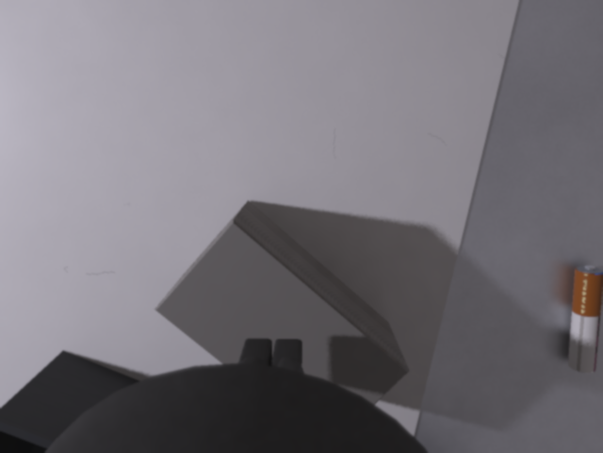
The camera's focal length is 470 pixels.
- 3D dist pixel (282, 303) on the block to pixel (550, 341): 0.128 m
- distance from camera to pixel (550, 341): 0.207 m
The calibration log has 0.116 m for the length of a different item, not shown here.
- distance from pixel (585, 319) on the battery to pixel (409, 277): 0.073 m
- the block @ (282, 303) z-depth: 0.158 m
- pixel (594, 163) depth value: 0.191 m
